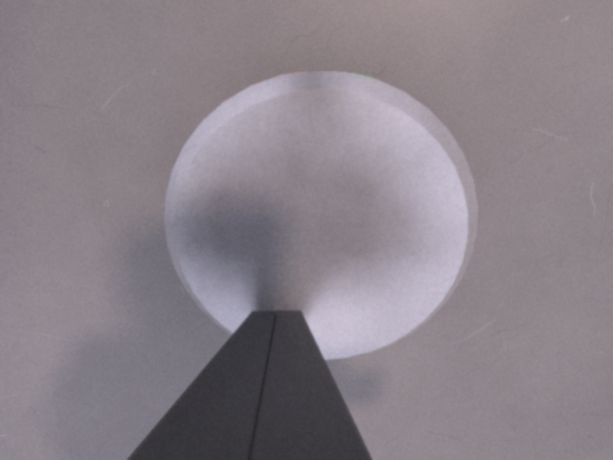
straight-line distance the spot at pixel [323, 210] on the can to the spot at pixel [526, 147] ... 7.6 cm.
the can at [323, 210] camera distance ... 9.5 cm.
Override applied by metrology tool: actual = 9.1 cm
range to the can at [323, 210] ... 9.1 cm.
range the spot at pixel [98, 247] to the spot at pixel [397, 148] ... 11 cm.
